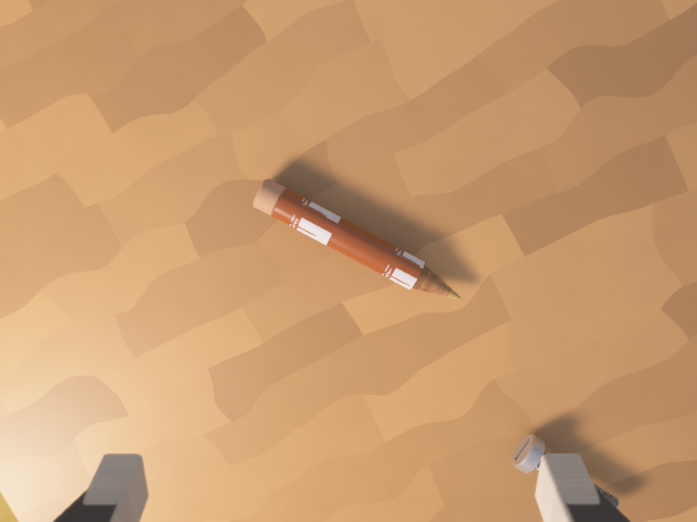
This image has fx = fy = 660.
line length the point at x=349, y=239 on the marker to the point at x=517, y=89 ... 13 centimetres
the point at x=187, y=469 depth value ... 43 centimetres
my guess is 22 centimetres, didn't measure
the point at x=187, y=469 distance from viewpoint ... 43 centimetres
